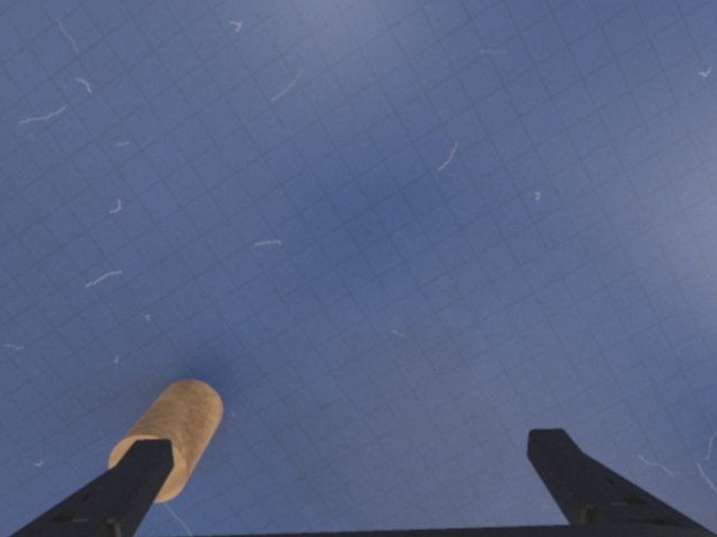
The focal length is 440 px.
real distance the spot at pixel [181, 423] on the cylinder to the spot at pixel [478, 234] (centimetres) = 16.2
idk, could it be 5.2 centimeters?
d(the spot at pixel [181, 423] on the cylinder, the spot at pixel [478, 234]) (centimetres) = 16.2
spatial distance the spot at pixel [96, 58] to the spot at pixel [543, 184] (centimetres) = 20.9
